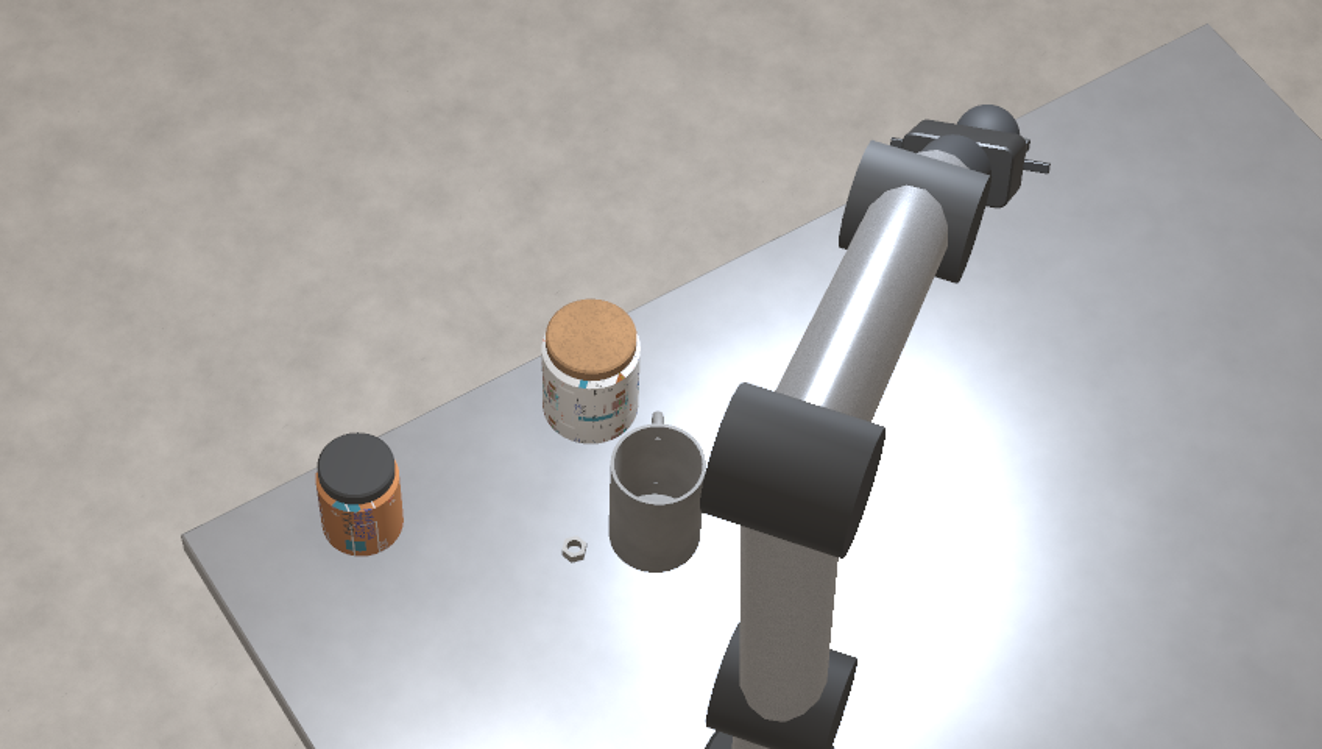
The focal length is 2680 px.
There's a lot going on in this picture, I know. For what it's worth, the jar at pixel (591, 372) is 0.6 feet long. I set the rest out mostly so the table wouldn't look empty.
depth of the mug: 10.6 feet.
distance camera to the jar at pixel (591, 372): 10.5 feet.
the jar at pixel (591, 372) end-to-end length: 0.6 feet.
